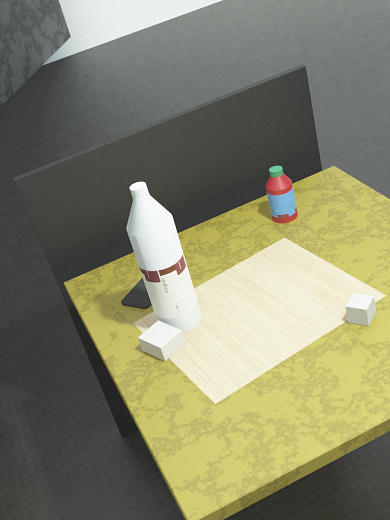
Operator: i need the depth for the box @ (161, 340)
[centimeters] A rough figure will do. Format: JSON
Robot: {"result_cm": 137}
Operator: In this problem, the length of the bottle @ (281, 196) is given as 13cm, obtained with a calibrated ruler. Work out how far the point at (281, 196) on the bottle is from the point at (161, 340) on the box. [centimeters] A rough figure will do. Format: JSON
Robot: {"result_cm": 46}
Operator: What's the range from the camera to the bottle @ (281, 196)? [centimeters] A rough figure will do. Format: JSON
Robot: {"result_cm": 159}
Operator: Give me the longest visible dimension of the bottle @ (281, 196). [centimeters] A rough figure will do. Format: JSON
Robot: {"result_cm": 13}
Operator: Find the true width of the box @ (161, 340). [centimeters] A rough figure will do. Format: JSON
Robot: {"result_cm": 7}
